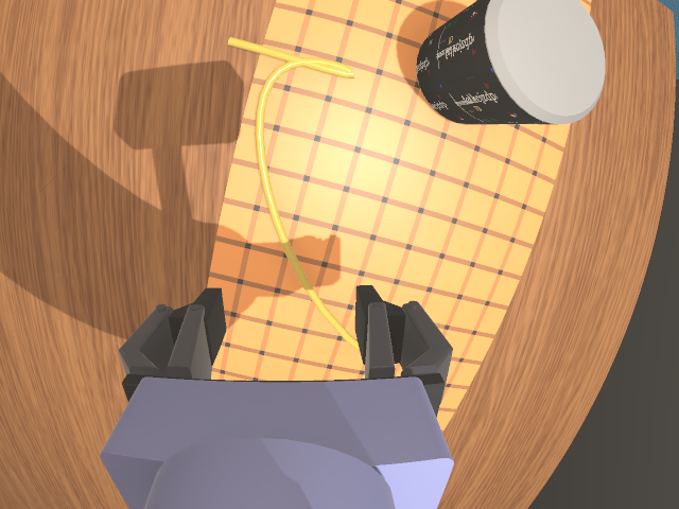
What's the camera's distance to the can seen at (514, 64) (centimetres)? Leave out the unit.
13.4
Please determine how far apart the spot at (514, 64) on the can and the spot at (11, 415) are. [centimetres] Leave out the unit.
55.8
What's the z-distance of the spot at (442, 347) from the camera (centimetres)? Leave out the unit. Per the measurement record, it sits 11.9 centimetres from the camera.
11.9
